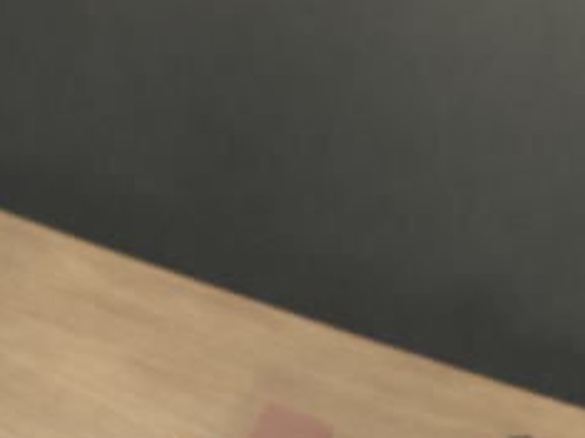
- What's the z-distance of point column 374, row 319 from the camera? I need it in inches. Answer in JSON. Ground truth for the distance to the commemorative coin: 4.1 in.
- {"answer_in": 31.9}
